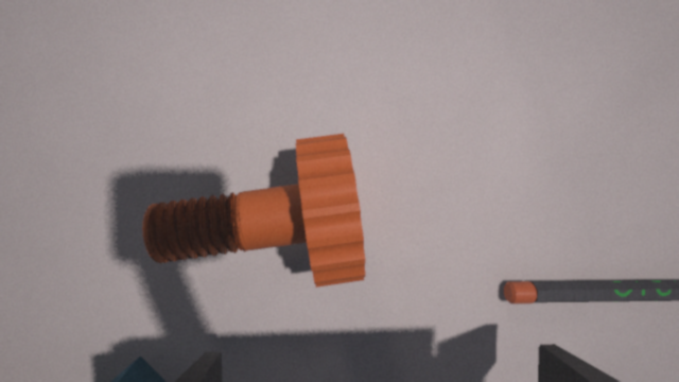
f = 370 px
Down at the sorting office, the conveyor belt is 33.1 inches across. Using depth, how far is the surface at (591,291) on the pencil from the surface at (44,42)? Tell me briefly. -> Somewhere around 9 inches.
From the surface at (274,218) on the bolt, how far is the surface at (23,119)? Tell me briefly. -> Roughly 4.1 inches in a straight line.
